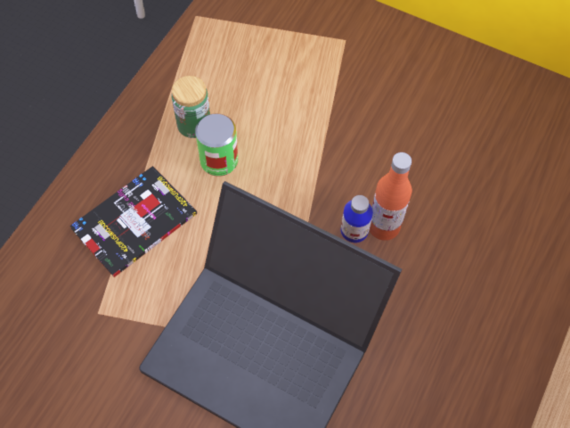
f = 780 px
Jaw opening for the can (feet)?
I'd put it at 0.2 feet.
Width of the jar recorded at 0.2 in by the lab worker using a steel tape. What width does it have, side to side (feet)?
0.2 in can't be right. It looks like about 0.2 feet.
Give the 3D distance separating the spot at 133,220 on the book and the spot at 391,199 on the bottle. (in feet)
~1.6 feet
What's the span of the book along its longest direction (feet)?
Roughly 0.6 feet.
